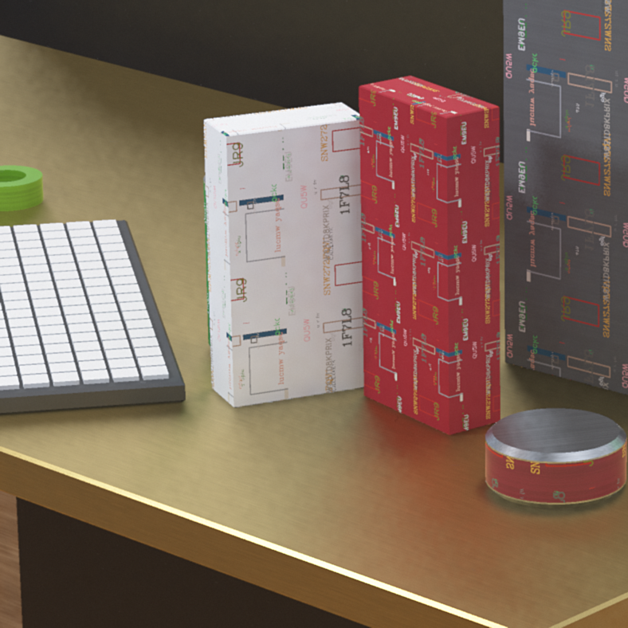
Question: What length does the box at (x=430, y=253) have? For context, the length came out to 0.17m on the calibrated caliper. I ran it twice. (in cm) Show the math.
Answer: True size ≈ 17.0 cm (your figure)
Answer: 17.0 cm
